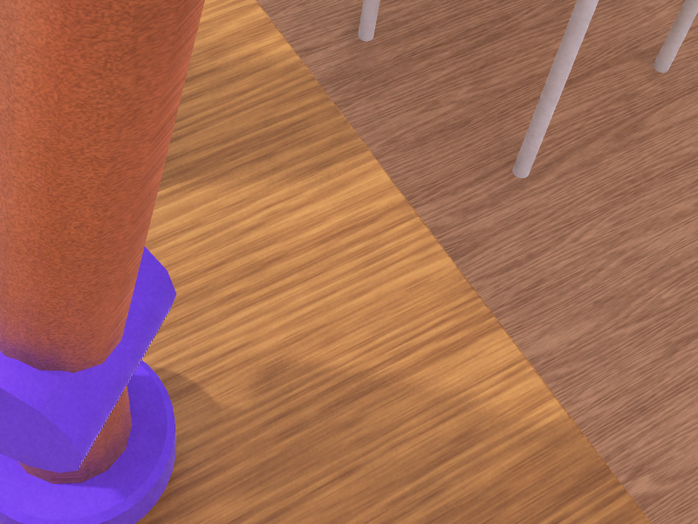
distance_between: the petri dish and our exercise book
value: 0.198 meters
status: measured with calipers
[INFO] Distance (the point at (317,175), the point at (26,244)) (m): 0.384
